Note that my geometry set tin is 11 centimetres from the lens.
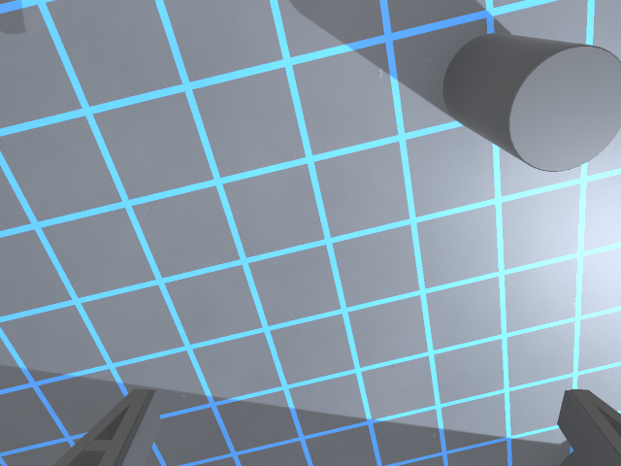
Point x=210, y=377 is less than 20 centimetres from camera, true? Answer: nope
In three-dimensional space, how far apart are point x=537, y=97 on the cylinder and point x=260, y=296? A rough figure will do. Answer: 14 centimetres
